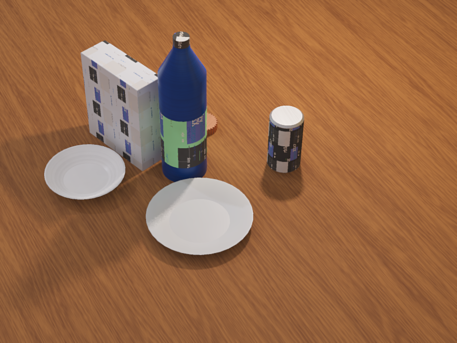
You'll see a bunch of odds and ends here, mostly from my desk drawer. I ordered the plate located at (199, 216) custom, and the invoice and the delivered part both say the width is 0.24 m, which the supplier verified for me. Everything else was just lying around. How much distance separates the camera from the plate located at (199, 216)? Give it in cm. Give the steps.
True span = 24.0 cm (as stated)
Edge pixels: (145, 216), (253, 216)
Apparent span = 253 - 145 = 108 px
Focal length ≈ 940 px
Depth = focal length · true span / apparent span = 940 · 24.0 / 108 = 208.9 cm
